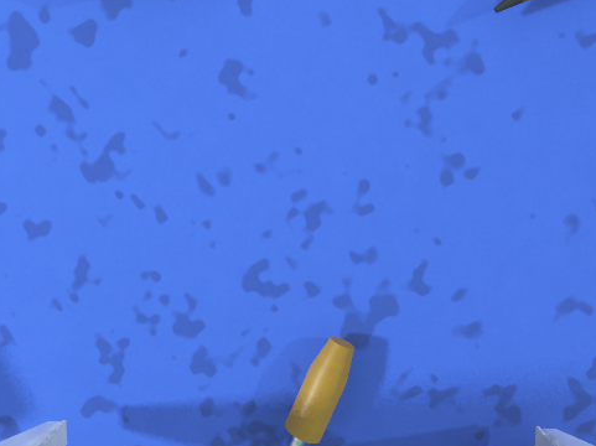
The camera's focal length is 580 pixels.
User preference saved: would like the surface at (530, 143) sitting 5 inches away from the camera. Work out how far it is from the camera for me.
4 inches
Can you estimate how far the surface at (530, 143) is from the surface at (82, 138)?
3 inches
